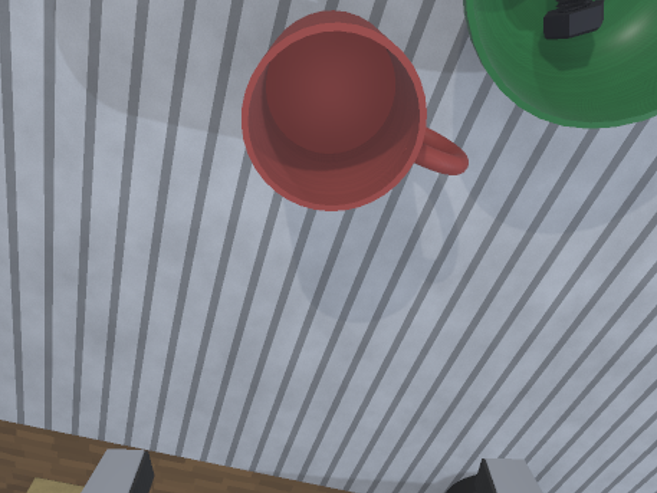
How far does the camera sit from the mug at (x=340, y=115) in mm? About 287 millimeters.
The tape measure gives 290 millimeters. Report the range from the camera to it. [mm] 290 millimeters.
